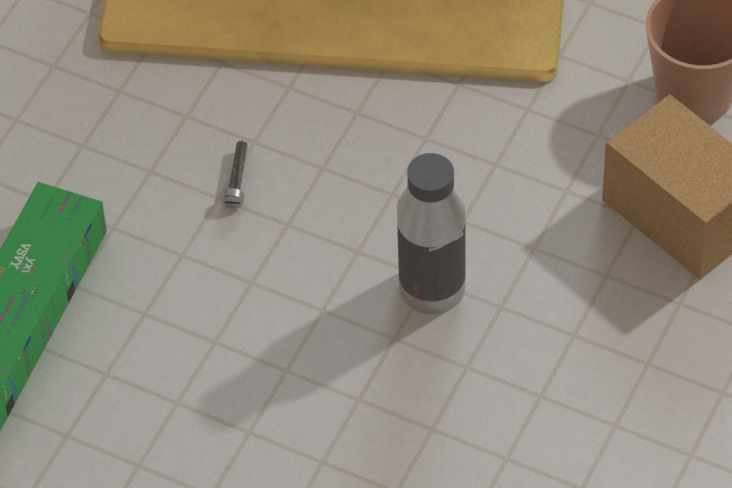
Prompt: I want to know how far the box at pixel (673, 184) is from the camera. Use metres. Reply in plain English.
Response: I'd say 2.17 m.

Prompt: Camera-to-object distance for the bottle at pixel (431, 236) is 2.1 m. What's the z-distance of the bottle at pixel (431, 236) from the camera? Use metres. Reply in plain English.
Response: The depth is 2.1 m.

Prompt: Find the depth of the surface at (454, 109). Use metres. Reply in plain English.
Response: 2.27 m from the camera.

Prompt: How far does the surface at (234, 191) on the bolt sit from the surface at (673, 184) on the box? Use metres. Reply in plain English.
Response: It comes to 0.3 m.

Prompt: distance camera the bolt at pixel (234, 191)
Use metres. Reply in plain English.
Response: It's 2.22 m away.

